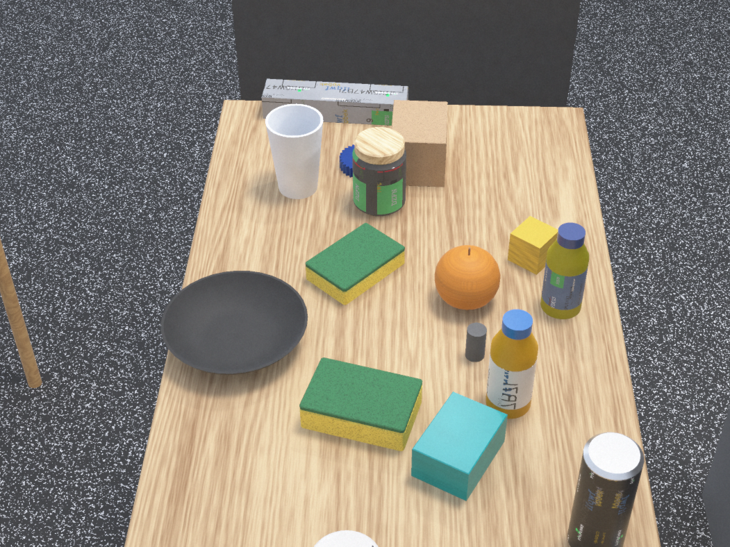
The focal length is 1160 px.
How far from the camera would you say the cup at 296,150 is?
Estimated at 141.5 cm.
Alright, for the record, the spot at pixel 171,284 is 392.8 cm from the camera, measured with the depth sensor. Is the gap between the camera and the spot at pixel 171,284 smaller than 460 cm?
yep
